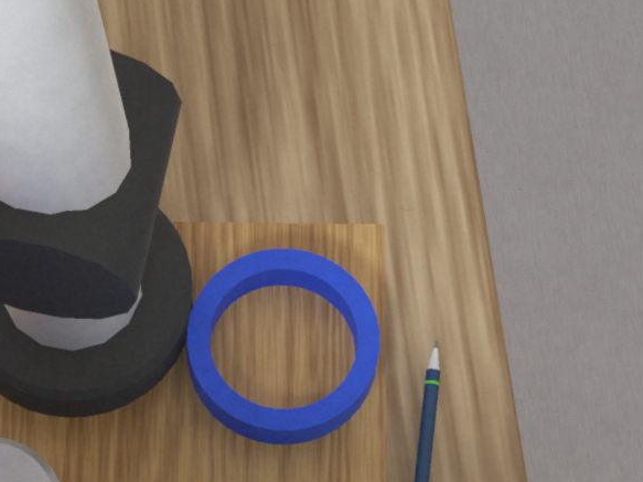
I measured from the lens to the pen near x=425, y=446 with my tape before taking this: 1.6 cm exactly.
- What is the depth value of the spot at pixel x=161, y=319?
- 1.61 metres
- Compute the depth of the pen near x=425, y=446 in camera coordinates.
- About 1.62 metres, going by the photo. Is 1.6 cm a typo?
